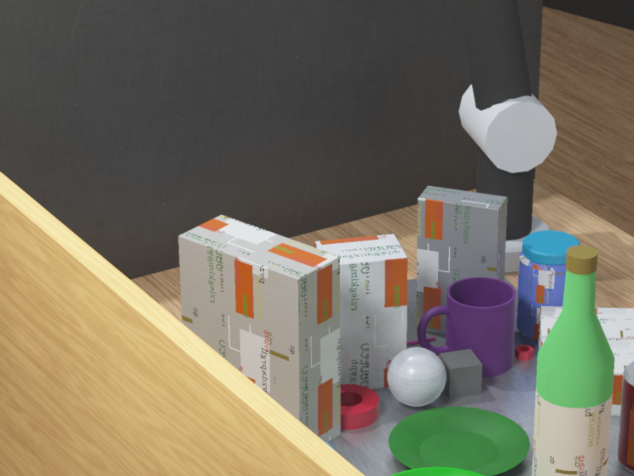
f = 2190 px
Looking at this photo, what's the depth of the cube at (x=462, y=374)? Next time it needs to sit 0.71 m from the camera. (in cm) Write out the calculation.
True size ≈ 4.1 cm
Opposite edges: (446, 375), (482, 370)
Size in the image = sqrt((482 - 446)^2 + (375 - 370)^2) = 36 px
Distance from the camera = focal length * true size / size in the image = 2190 * 4.1 / 36 = 249.4 cm
